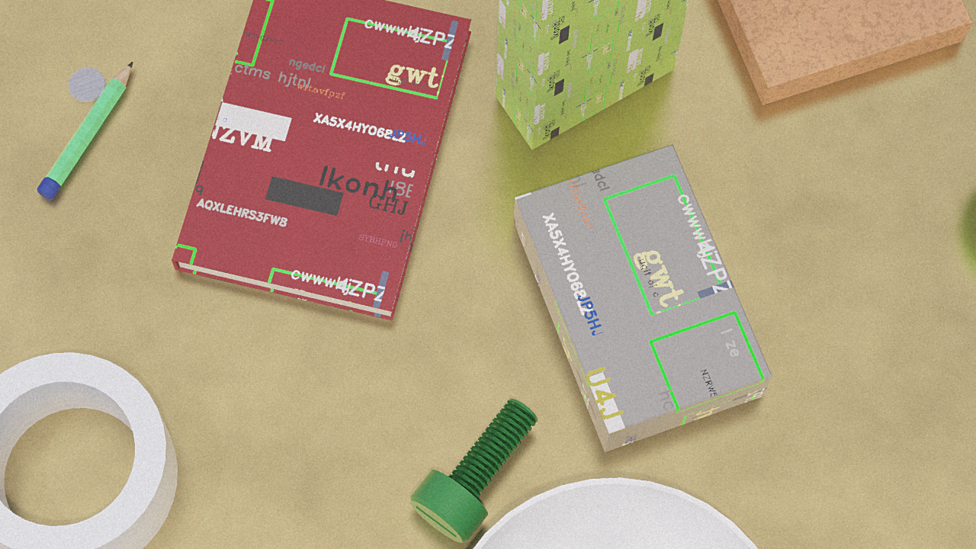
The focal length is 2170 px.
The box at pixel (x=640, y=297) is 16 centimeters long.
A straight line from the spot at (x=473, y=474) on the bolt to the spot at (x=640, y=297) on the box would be 14.3 centimeters long.
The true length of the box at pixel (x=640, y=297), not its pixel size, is 16 centimeters.
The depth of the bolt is 124.6 centimeters.
